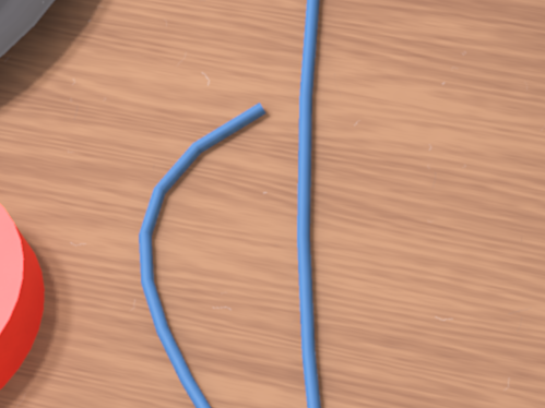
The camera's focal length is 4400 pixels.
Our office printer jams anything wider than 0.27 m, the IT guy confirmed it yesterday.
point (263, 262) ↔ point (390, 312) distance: 0.06 m
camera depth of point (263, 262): 1.74 m
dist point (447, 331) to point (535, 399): 0.05 m
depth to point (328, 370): 1.7 m
